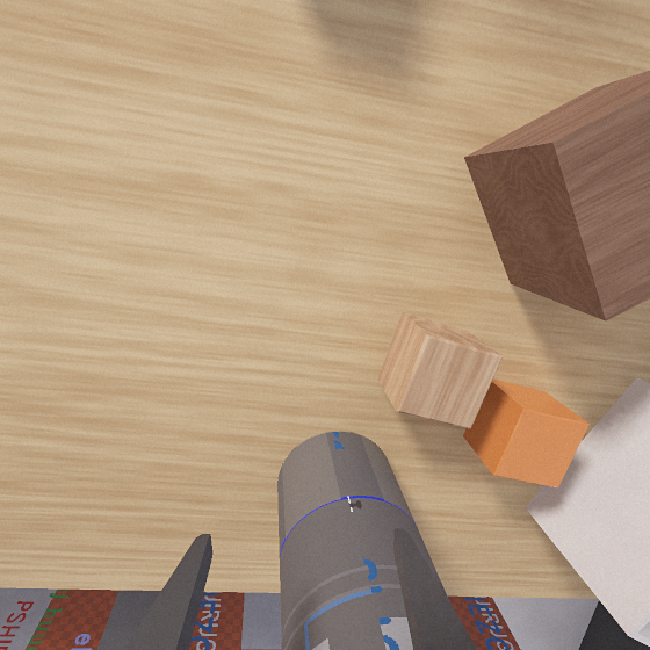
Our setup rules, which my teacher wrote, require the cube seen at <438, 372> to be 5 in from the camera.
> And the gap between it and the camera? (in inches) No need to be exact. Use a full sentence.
The depth of the cube seen at <438, 372> is 6 in.
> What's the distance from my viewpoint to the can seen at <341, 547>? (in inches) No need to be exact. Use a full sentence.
The z-distance from the camera to the can seen at <341, 547> is 5 in.
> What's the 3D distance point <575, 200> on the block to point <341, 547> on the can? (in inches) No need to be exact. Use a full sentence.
In the real scene, point <575, 200> on the block and point <341, 547> on the can are separated by 5 in, point to point.
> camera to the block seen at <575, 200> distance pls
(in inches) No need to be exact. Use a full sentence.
The camera sees the block seen at <575, 200> at a depth of 5 in.
